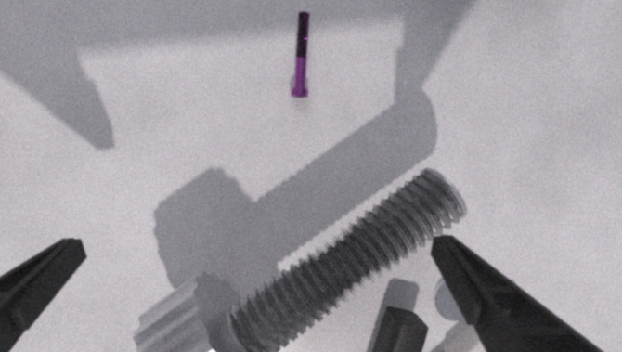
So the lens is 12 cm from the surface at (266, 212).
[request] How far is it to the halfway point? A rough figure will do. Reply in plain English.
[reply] It works out to 6 cm.
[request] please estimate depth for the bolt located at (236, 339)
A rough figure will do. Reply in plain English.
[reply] The depth is 9 cm.
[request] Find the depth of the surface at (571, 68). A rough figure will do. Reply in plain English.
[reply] 13 cm from the camera.
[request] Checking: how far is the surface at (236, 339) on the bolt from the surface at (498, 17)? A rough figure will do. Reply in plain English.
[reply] It comes to 13 cm.
